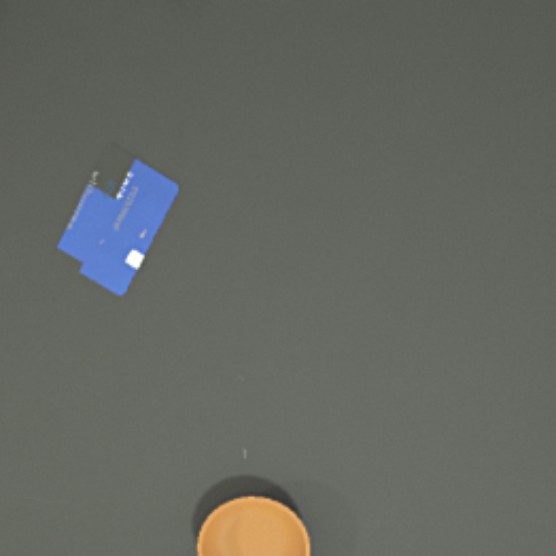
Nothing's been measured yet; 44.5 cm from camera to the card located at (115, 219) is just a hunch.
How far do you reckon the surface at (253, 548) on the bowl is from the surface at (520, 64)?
Roughly 38.3 cm.

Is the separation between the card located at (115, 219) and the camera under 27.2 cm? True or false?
False.

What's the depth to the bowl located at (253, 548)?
Roughly 37.5 cm.

